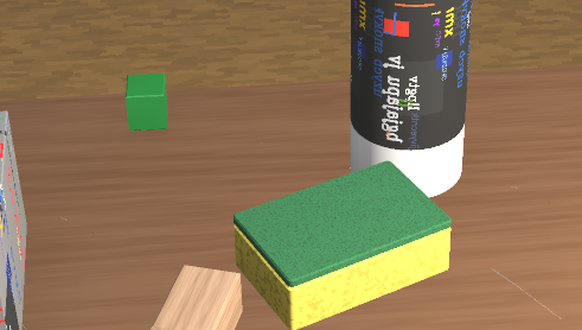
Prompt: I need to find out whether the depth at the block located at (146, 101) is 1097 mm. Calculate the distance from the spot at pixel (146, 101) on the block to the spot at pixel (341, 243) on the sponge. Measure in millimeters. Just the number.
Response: 223

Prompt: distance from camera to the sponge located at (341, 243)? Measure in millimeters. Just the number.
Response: 827

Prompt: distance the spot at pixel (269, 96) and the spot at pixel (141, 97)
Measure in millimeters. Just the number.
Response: 100

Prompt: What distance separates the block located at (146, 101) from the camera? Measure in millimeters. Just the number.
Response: 984

